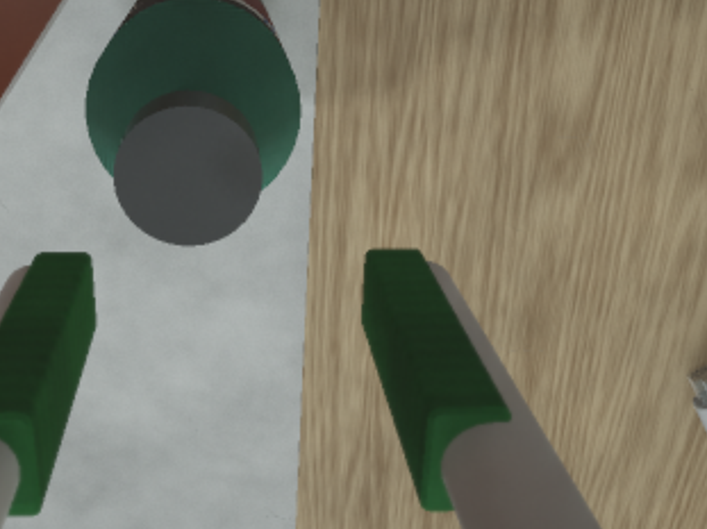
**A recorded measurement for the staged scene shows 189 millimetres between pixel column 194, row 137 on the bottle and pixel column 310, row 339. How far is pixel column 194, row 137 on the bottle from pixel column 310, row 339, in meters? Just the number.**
0.189

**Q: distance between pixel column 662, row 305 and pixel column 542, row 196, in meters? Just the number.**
0.071

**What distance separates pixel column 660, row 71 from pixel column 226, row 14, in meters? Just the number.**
0.183

